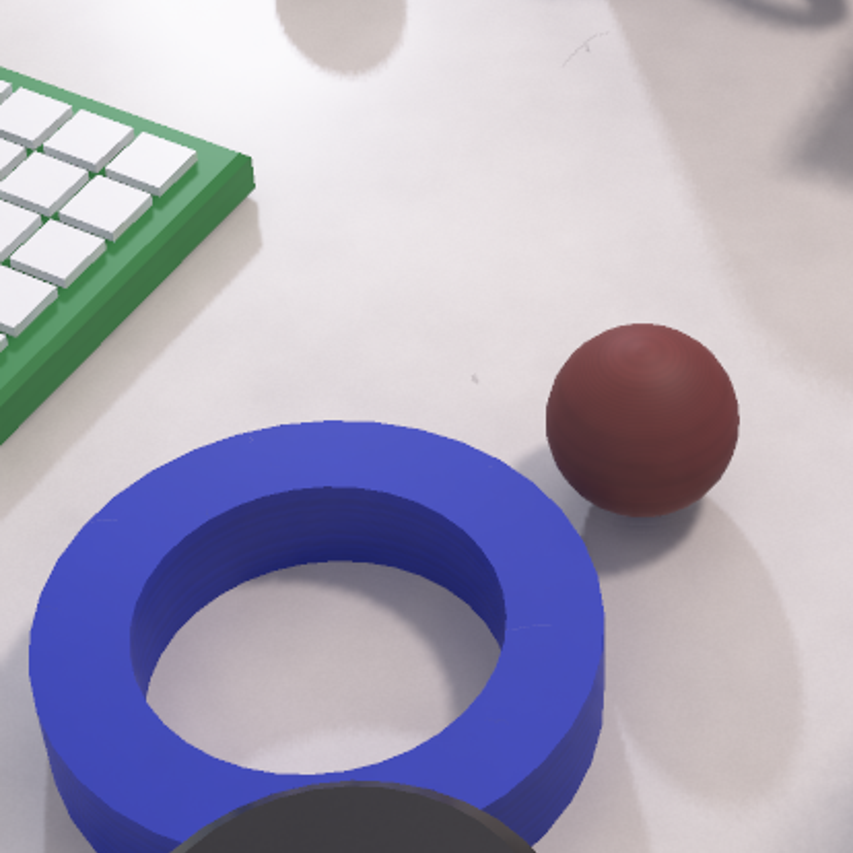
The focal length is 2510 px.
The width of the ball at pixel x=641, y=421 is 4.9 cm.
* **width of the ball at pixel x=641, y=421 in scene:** 4.9 cm.
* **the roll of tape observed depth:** 63.9 cm.
